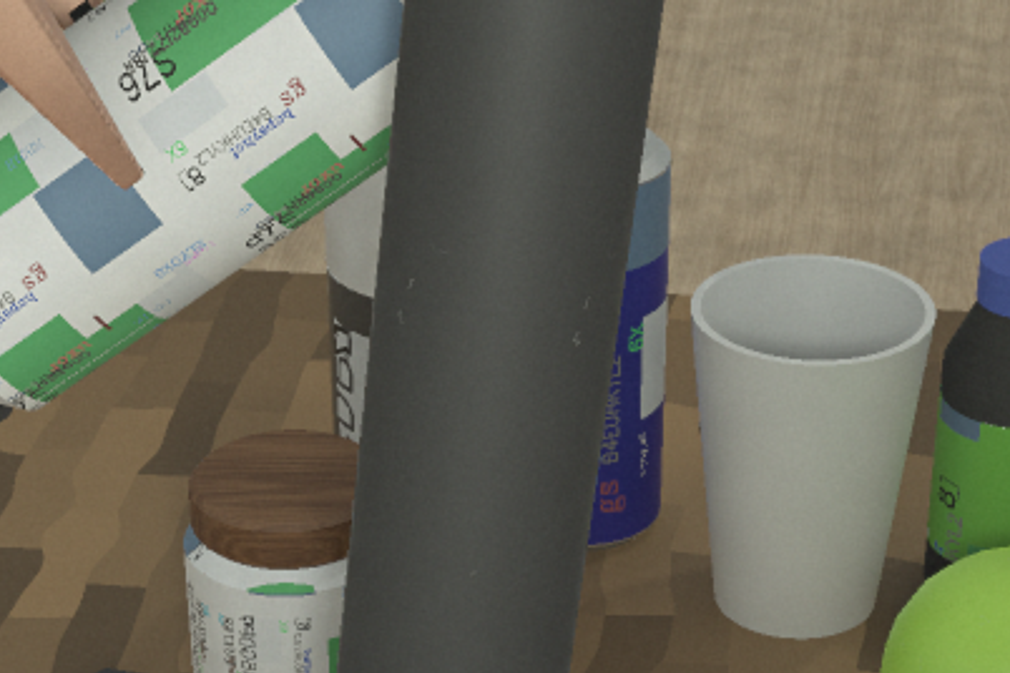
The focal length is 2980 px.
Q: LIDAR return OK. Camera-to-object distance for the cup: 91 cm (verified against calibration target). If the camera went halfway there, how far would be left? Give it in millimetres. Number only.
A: 455
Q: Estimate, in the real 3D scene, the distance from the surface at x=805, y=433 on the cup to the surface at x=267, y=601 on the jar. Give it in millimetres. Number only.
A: 185
